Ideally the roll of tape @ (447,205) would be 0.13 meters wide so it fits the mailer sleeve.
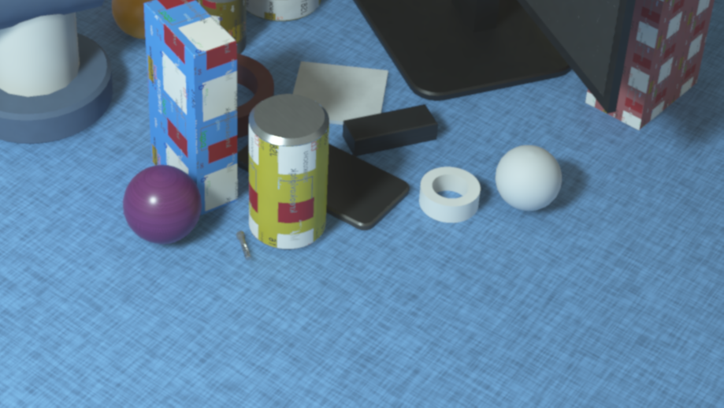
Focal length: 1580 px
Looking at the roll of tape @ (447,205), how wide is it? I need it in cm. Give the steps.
Depth ≈ 136.5 cm
Edges: (419, 192), (478, 197)
Apparent span = sqrt((478 - 419)^2 + (197 - 192)^2) = 59 px
Real span = depth * apparent span / focal length = 136.5 * 59 / 1580 = 5.1 cm
